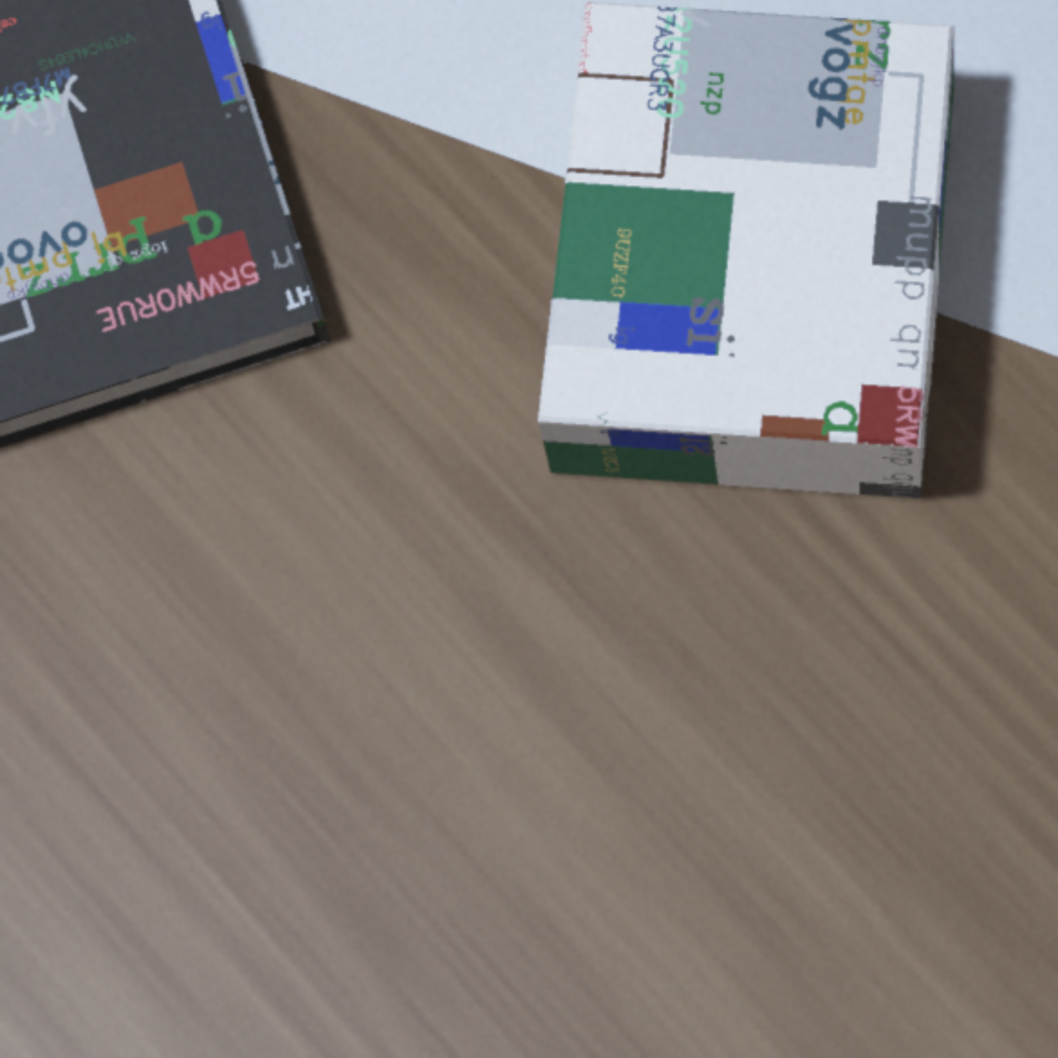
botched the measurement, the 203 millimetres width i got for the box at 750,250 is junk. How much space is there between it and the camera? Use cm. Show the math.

Real size ~ 7.2 cm
Endpoints: (560, 233), (940, 264)
Apparent size = sqrt((940 - 560)**2 + (264 - 233)**2) = 381 px
Focal length ~ 4900 px
Distance from the camera = focal length * real size / apparent size = 4900 * 7.2 / 381 = 92.6 cm
